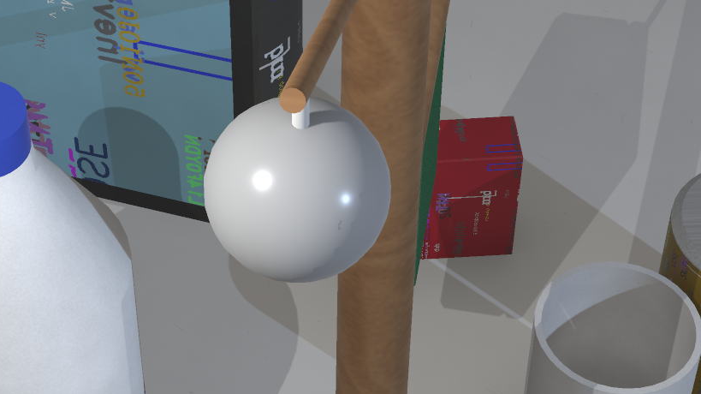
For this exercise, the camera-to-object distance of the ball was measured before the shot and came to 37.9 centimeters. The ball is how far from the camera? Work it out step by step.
Distance from the camera ~ 37.9 cm (given)
No estimate is needed, so the answer is 37.9 cm.
